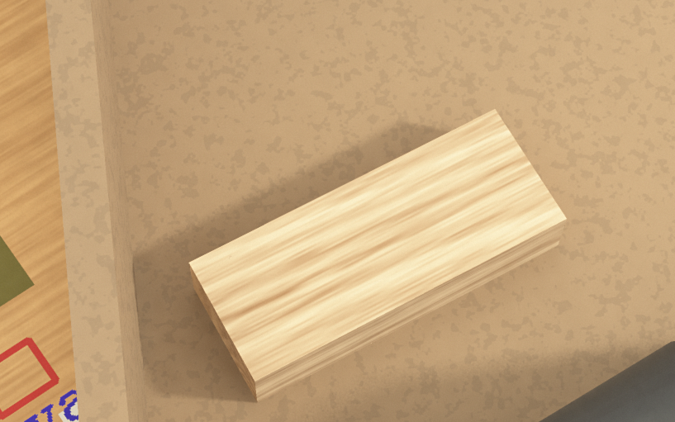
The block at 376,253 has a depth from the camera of 48 cm.
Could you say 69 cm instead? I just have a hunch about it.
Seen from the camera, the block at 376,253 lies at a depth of 48 cm.
